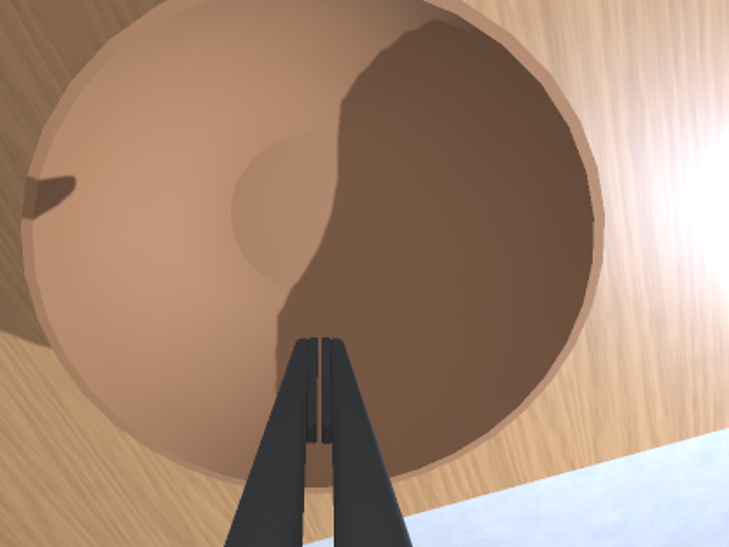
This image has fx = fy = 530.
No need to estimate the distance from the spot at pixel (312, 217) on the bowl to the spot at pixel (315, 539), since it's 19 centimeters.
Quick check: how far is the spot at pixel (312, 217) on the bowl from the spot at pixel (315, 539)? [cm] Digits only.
19
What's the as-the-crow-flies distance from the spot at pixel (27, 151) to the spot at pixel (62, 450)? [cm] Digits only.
14.8
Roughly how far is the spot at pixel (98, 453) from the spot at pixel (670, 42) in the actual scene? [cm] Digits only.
29.9
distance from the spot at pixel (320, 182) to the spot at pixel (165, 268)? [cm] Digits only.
6.7
